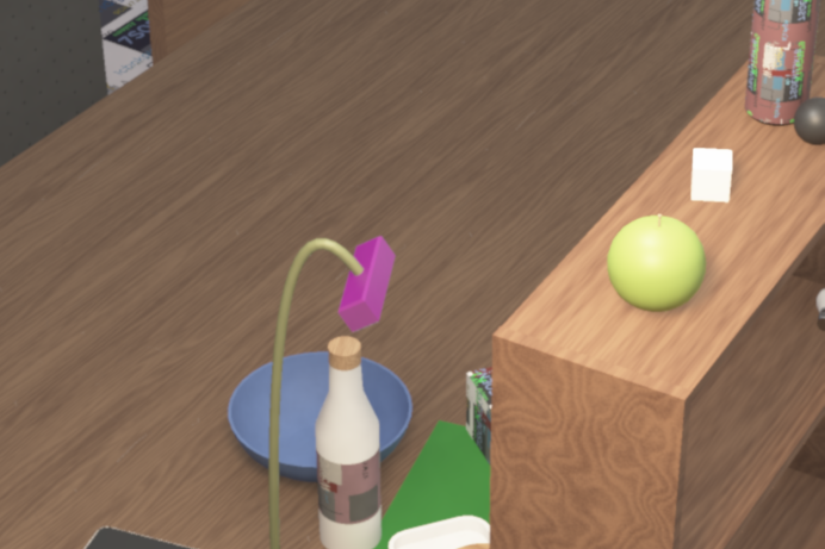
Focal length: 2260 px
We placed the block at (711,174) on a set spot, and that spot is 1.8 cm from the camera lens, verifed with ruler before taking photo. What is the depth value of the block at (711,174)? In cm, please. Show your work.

1.8 cm can't be right, so I'll go by the picture.
Actual size ≈ 2.9 cm
Opposite edges: (693, 174), (730, 176)
Size in pixels = sqrt((730 - 693)^2 + (176 - 174)^2) = 37 px
Depth = focal length * actual size / size in pixels = 2260 * 2.9 / 37 = 177.1 cm
